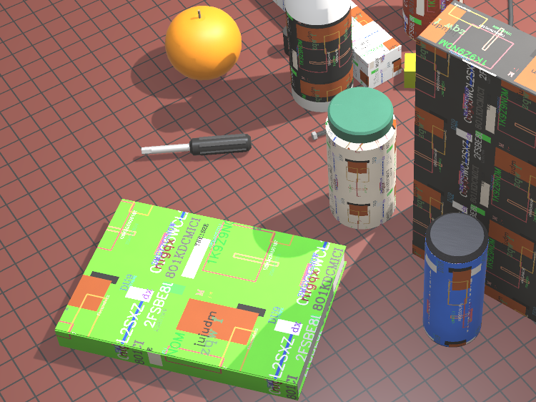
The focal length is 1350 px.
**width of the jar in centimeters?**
That'd be about 6 cm.

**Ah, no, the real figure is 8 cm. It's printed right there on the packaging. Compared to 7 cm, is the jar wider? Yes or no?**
Yes

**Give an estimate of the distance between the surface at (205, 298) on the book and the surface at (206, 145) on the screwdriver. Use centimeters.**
I get 24 cm.

